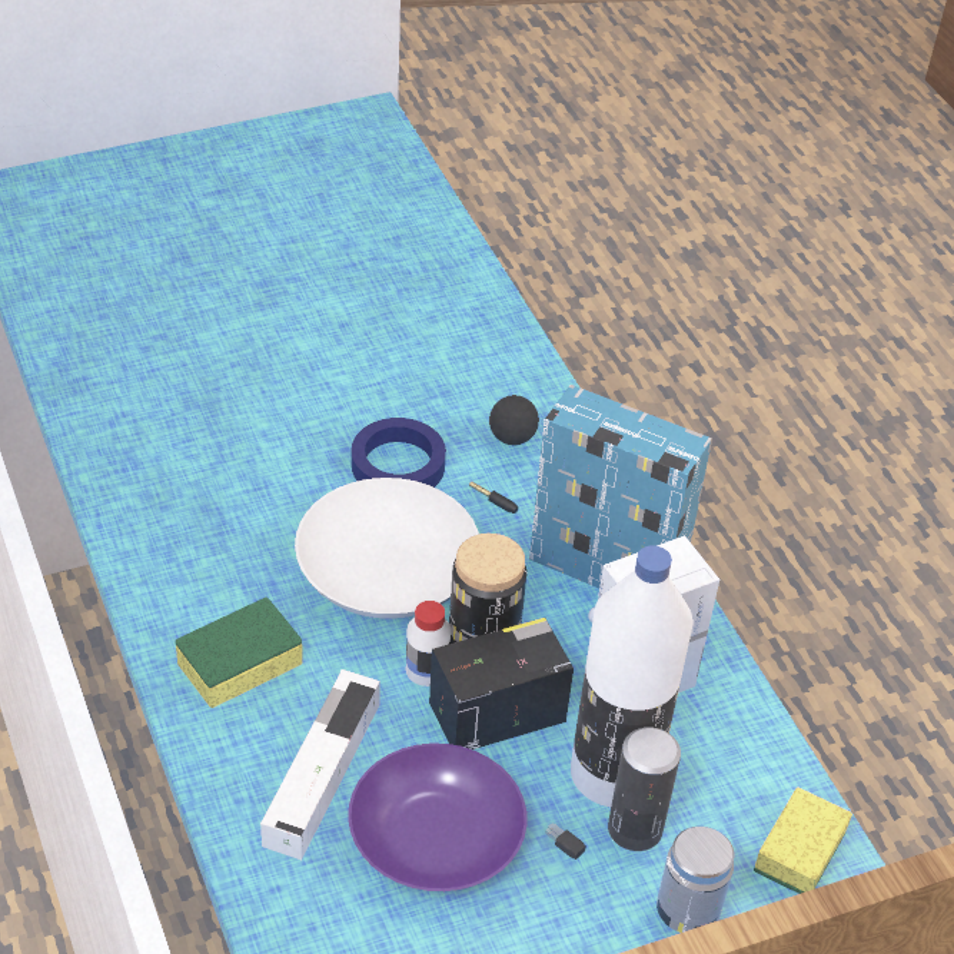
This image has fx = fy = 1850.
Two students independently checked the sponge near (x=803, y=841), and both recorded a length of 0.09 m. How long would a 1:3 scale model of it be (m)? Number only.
0.03
